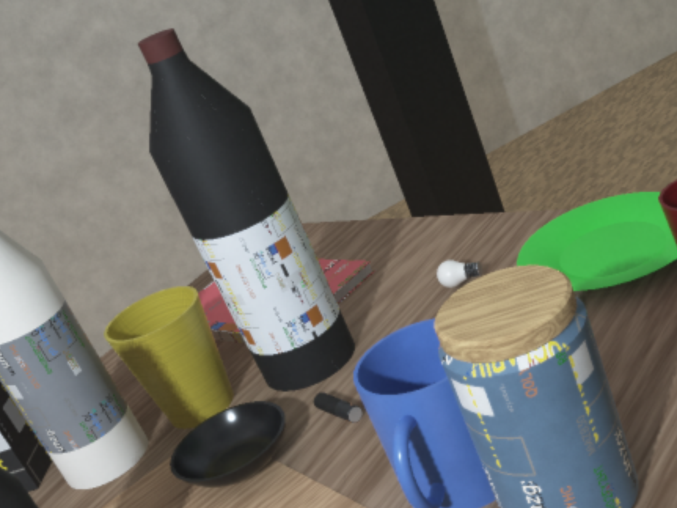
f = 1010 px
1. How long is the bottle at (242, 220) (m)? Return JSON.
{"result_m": 0.315}
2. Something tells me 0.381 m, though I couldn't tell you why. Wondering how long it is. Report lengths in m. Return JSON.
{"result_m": 0.315}
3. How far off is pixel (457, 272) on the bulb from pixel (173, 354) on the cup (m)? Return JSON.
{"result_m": 0.267}
